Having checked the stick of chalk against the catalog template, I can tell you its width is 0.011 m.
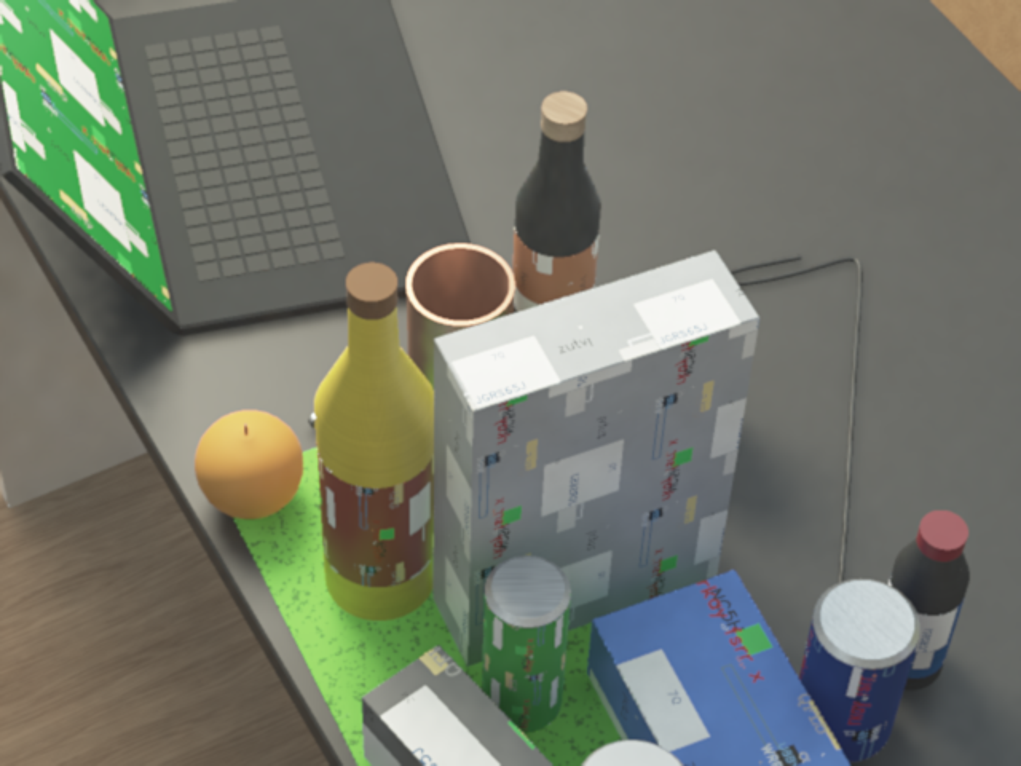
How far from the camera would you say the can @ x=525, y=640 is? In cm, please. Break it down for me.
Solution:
Real size ≈ 5.1 cm
Endpoints: (484, 641), (566, 647)
Apparent size = √((566 − 484)² + (647 − 641)²) = 82 px
Focal length ≈ 2350 px
Depth = focal length × real size ÷ apparent size = 2350 × 5.1 ÷ 82 = 146.2 cm
